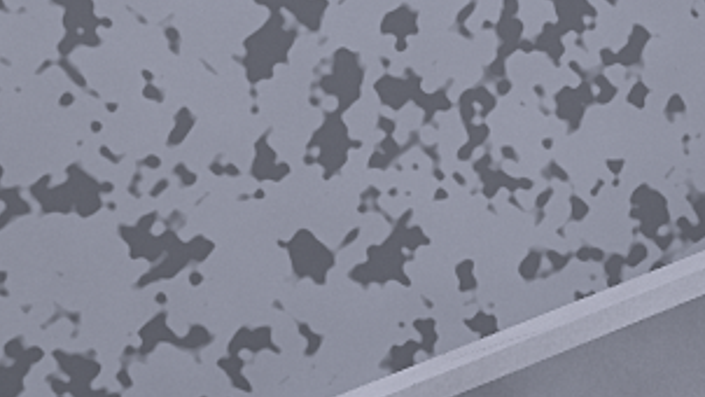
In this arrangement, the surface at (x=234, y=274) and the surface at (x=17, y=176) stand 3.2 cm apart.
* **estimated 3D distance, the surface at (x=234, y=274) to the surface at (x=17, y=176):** 3.2 cm
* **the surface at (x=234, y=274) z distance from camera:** 13.6 cm
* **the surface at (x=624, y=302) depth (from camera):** 12.9 cm
